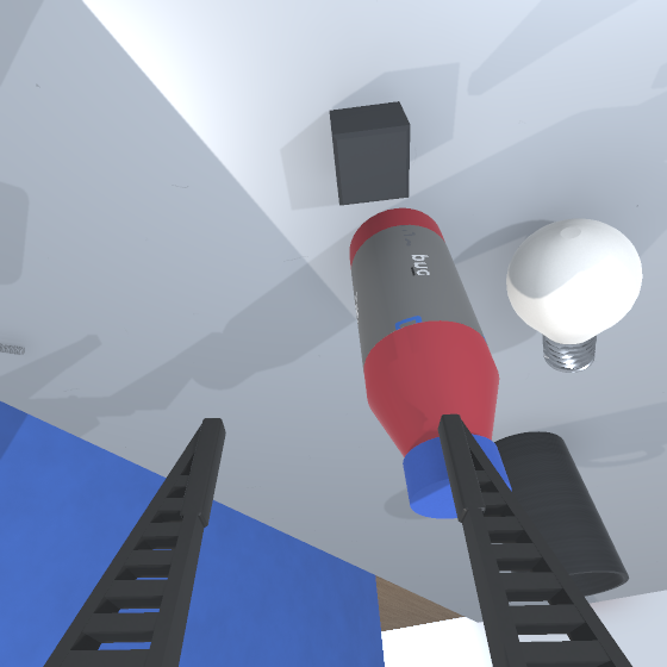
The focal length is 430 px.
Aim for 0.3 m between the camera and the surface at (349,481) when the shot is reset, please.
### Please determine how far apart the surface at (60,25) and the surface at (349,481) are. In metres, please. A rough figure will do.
0.37

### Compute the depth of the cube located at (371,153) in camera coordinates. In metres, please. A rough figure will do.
0.15

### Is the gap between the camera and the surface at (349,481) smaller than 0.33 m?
No

